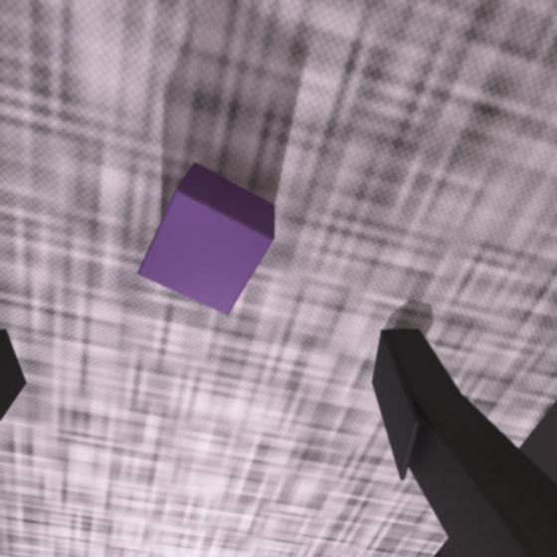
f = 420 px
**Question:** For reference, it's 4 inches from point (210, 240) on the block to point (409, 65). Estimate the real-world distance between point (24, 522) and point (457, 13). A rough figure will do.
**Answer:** I get 15 inches.

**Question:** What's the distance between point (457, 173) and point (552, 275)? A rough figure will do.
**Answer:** Straight line: 3 inches.

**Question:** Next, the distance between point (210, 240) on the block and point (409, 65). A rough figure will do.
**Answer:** The answer is 4 inches.

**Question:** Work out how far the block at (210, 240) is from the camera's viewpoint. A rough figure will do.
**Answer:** The camera is 6 inches from the block at (210, 240).

